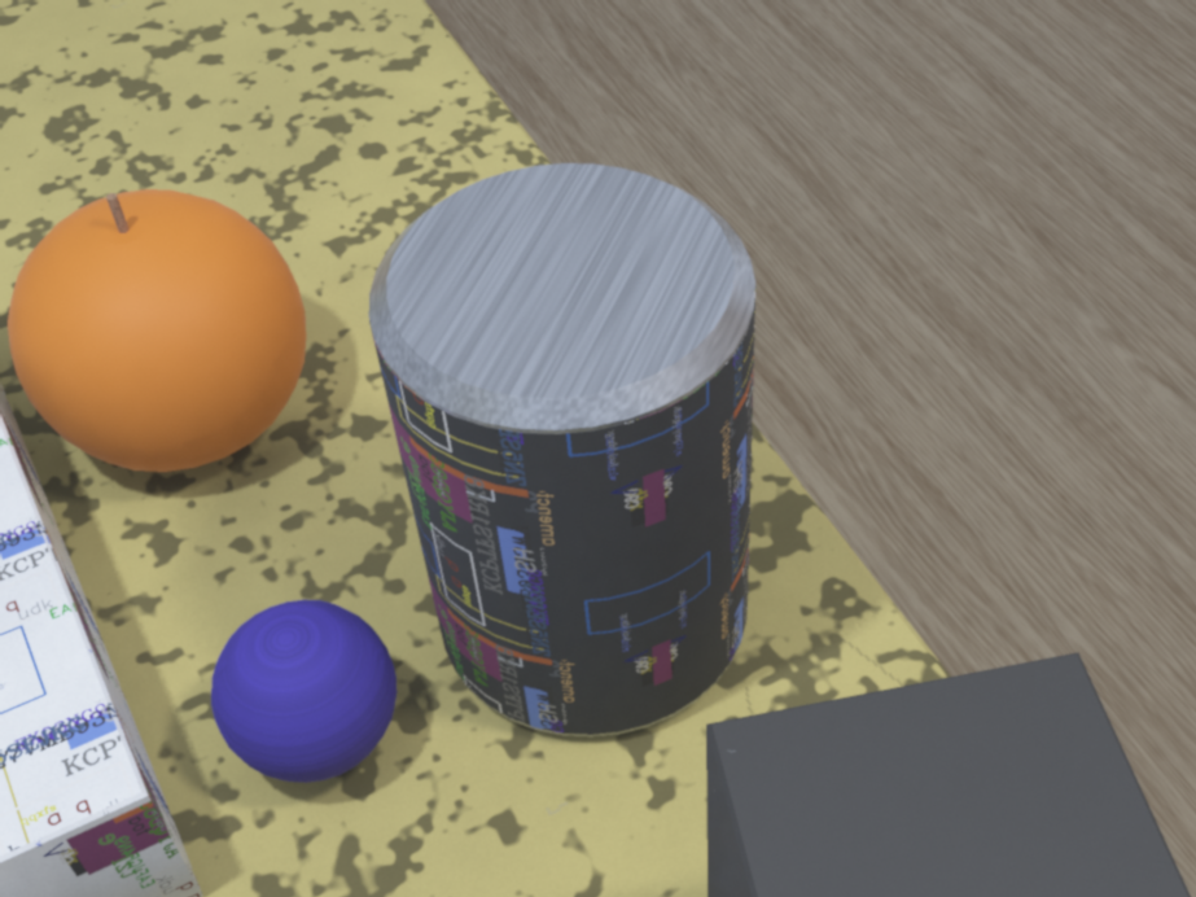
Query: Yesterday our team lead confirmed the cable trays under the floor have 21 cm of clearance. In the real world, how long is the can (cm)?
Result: 12.5
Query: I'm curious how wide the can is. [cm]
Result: 7
